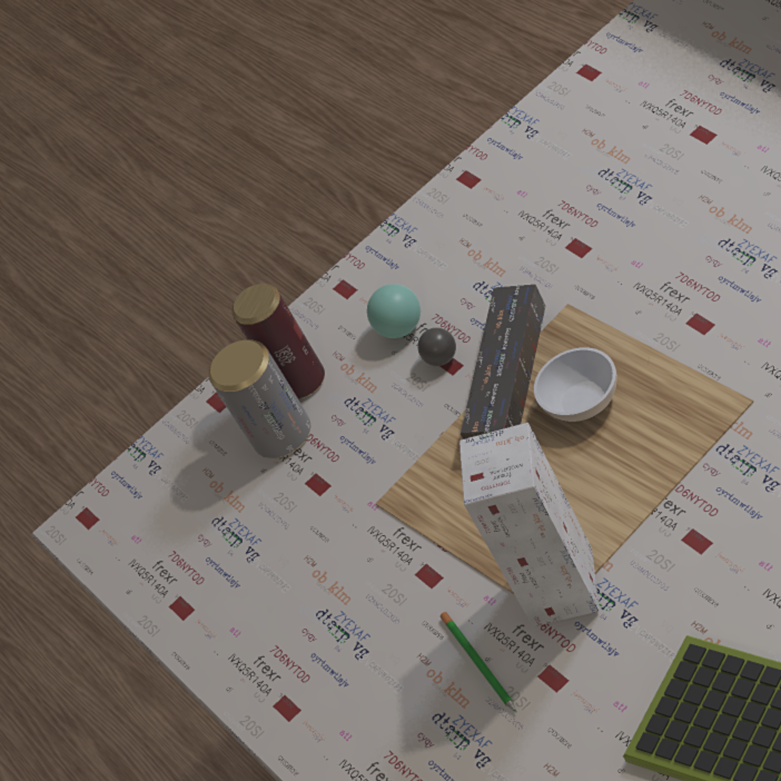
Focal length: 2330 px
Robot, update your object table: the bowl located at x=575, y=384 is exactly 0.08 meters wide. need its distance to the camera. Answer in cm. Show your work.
Real span = 8.0 cm (your figure)
Edge pixels: (539, 403), (614, 366)
Span in pixels = sqrt((614 - 539)^2 + (403 - 366)^2) = 84 px
Depth = focal length * real span / span in pixels = 2330 * 8.0 / 84 = 221.9 cm
